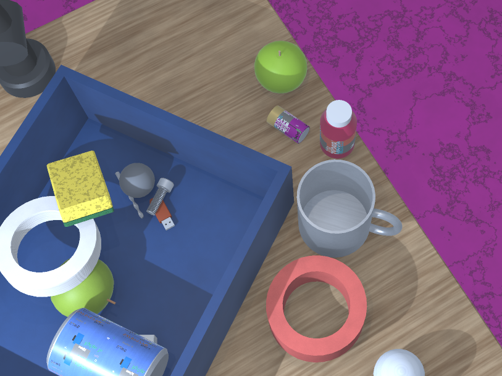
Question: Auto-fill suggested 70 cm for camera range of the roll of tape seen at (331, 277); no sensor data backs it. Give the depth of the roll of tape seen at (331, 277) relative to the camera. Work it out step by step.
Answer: True size ≈ 11.2 cm
Opposite edges: (266, 308), (366, 308)
Size in the image = 366 - 266 = 100 px
Focal length ≈ 860 px
Distance from the camera = focal length × true size / size in the image = 860 × 11.2 / 100 = 96.3 cm
